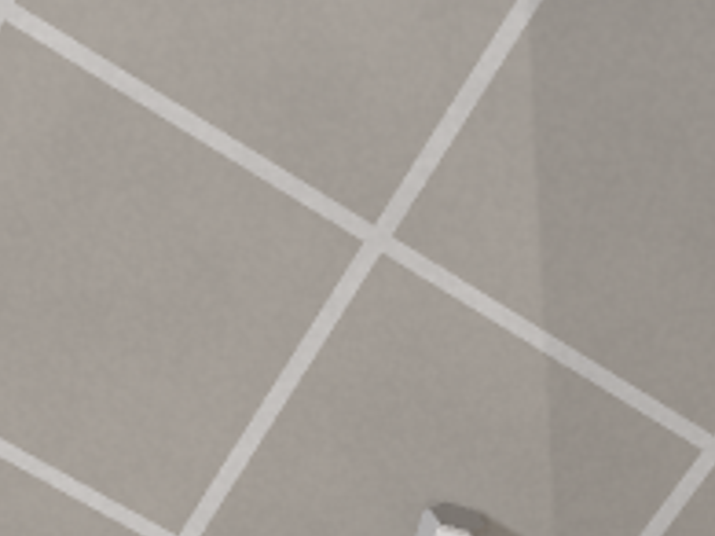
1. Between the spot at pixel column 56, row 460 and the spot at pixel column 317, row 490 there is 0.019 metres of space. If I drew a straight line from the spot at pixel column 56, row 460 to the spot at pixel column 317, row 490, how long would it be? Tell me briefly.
You said it's 0.019 metres.
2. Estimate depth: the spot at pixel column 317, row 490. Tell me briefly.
It's 0.121 metres away.
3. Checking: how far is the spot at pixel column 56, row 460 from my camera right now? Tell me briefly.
It's 0.123 metres away.
